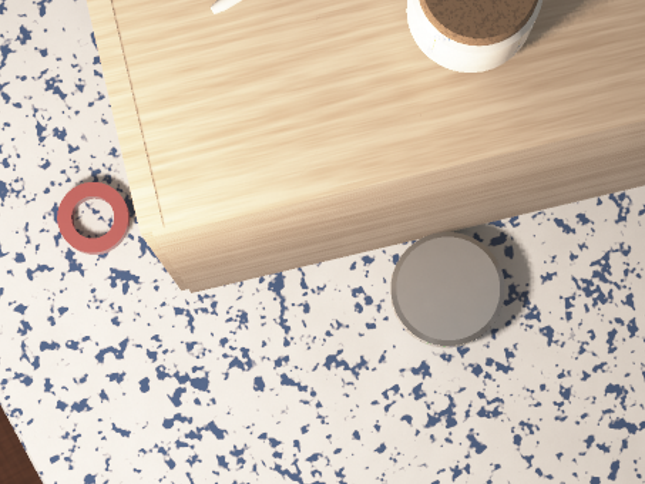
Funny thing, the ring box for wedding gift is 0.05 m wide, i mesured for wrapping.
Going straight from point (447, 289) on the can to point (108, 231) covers 0.26 m.
